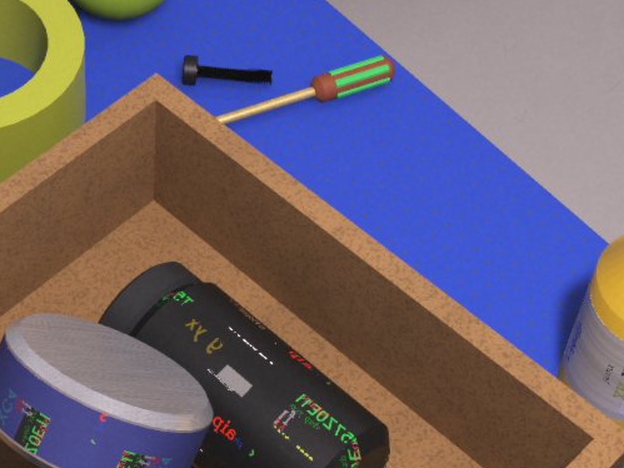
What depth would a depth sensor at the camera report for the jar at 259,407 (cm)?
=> Approx. 64.7 centimetres.
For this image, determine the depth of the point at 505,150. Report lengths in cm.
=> Approx. 188.9 centimetres.
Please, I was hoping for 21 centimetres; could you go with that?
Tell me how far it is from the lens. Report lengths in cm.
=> Approx. 188.9 centimetres.
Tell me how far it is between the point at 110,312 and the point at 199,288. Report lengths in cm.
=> Approx. 3.8 centimetres.
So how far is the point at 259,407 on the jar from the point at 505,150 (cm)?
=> Approx. 127.5 centimetres.
